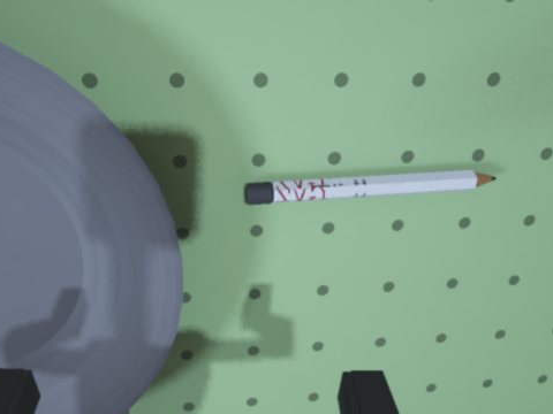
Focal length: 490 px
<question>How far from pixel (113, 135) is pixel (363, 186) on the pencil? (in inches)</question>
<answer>About 3.9 inches.</answer>
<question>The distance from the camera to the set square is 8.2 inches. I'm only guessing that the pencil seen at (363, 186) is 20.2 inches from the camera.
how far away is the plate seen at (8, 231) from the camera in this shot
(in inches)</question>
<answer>About 7.2 inches.</answer>
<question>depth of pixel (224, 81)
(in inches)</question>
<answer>About 7.1 inches.</answer>
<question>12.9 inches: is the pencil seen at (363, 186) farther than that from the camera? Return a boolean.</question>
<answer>False</answer>
